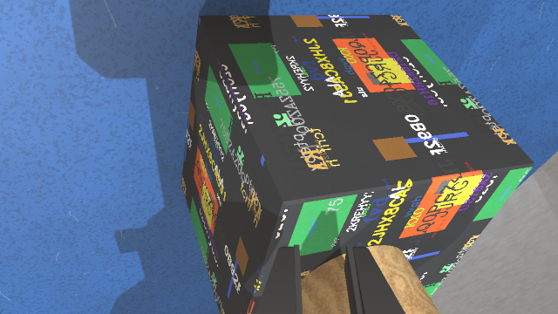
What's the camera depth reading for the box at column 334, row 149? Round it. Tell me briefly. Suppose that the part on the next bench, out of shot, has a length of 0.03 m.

Its depth is about 0.15 m.

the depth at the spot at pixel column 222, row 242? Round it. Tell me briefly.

The depth is 0.19 m.

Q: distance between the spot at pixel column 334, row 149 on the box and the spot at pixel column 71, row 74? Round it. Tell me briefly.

I'd say 0.1 m.

